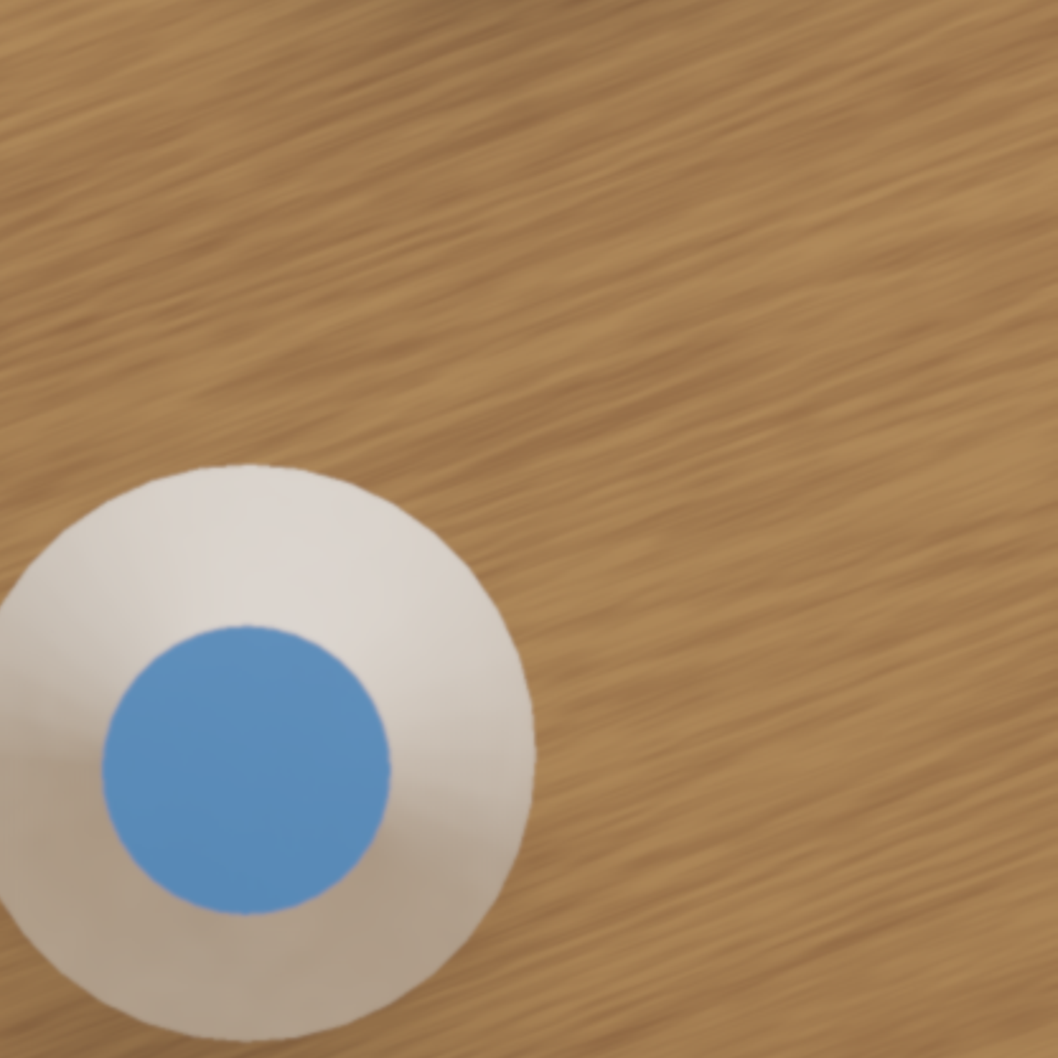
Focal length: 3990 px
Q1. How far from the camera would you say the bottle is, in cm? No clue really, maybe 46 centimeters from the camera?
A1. 41.3 cm

